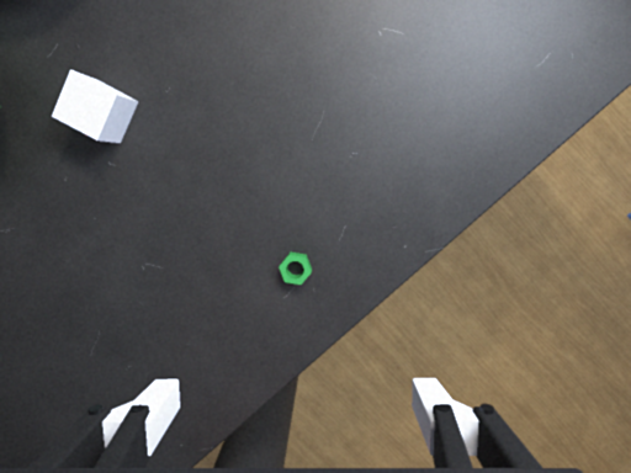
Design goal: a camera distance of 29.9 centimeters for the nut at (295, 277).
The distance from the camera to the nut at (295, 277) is 39.2 centimeters.
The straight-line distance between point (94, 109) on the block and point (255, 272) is 19.2 centimeters.
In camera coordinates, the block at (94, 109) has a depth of 34.5 centimeters.
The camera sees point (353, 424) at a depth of 132.4 centimeters.
